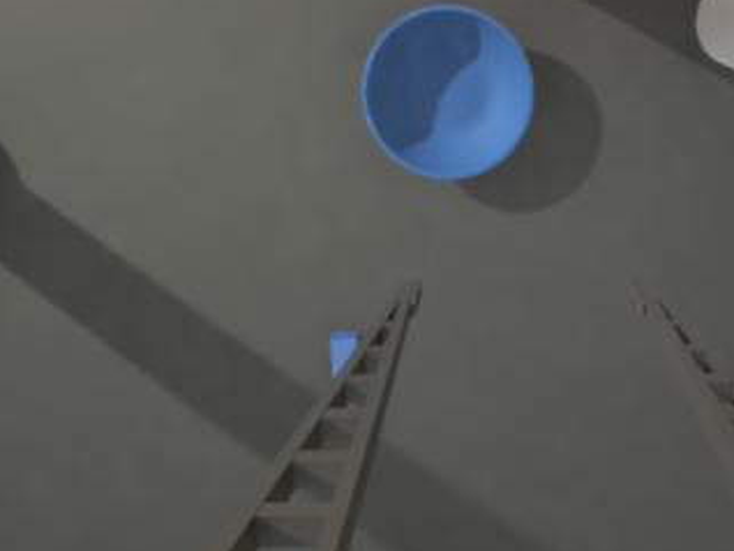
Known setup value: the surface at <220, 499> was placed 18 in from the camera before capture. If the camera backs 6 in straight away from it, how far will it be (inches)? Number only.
24

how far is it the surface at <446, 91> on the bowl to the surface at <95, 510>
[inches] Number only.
16

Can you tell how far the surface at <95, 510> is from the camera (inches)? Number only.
19

